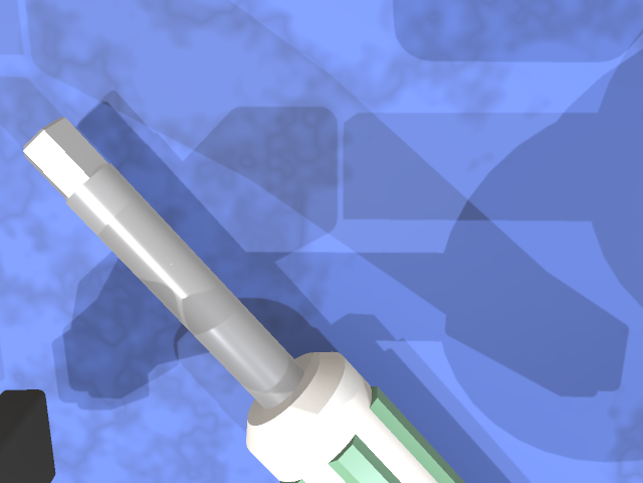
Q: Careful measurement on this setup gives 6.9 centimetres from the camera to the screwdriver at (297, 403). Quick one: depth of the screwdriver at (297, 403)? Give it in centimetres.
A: 6.9 centimetres
